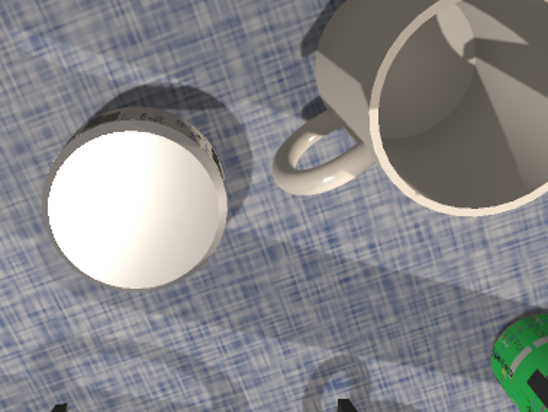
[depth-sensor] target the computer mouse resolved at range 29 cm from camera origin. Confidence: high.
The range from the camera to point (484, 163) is 25.1 cm.
